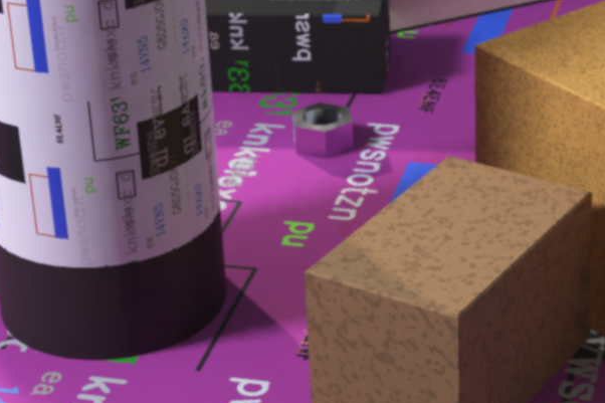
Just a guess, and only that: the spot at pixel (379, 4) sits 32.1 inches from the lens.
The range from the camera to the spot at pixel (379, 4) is 35.3 inches.
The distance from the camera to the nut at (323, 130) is 33.3 inches.
